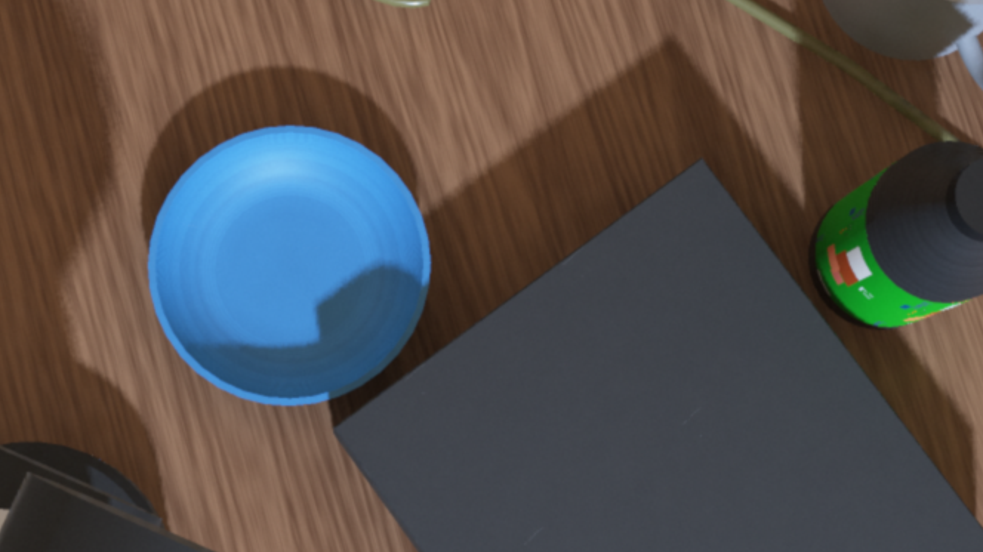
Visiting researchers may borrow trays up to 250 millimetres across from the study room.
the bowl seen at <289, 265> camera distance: 952 millimetres.
